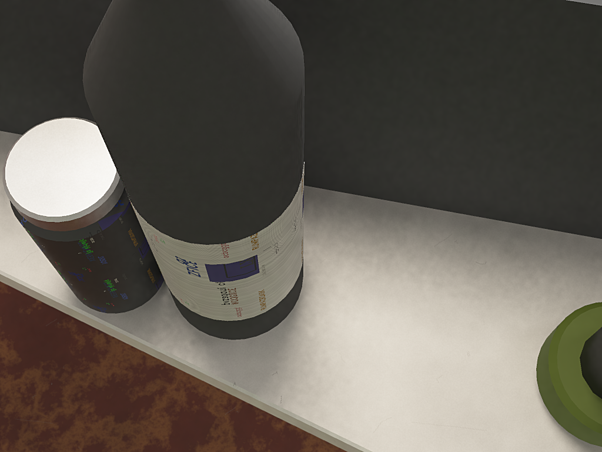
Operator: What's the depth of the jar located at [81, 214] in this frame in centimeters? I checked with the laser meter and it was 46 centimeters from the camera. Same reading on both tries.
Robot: The distance between the lens and the jar located at [81, 214] is 46 centimeters.
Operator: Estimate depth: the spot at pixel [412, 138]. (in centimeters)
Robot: Seen from the camera, the spot at pixel [412, 138] lies at a depth of 55.5 centimeters.
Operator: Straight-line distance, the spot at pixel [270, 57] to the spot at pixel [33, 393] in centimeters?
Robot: Measured in 3D, the distance from the spot at pixel [270, 57] to the spot at pixel [33, 393] is 128.4 centimeters.
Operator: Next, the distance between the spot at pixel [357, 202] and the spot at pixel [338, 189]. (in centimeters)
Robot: As the crow flies, the spot at pixel [357, 202] to the spot at pixel [338, 189] is 1.8 centimeters.
